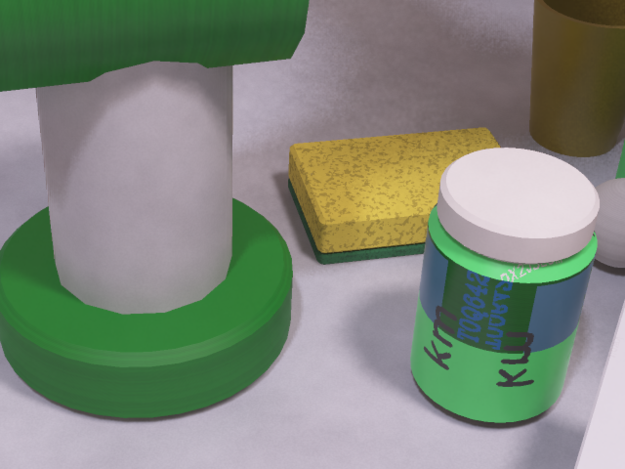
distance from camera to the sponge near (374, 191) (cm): 54
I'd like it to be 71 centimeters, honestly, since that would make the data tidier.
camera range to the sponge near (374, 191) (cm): 54
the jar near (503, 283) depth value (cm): 40
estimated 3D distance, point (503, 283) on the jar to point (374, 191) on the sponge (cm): 14
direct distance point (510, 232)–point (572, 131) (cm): 23
